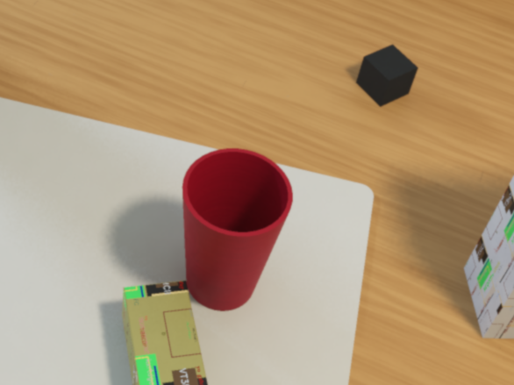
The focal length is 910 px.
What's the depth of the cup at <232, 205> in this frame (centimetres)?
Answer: 61.5 cm
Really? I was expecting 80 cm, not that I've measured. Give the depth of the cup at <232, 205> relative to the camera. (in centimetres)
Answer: 61.5 cm
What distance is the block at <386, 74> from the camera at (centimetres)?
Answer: 74.8 cm
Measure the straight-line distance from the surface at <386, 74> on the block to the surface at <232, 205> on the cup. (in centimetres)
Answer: 21 cm
